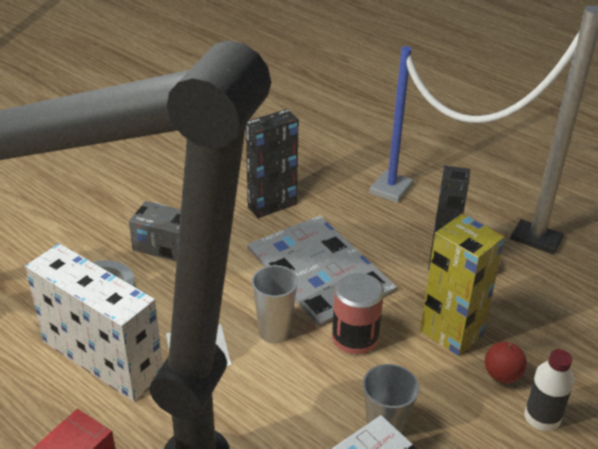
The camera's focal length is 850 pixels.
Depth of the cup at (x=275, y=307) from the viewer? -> approximately 1.271 metres
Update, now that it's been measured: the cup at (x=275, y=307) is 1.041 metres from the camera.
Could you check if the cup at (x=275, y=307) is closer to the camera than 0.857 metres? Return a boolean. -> false
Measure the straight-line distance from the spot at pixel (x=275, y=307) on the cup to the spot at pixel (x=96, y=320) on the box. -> approximately 0.215 metres
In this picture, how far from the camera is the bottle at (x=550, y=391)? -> approximately 0.951 metres
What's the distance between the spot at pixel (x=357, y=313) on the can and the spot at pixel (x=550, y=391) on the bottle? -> approximately 0.238 metres
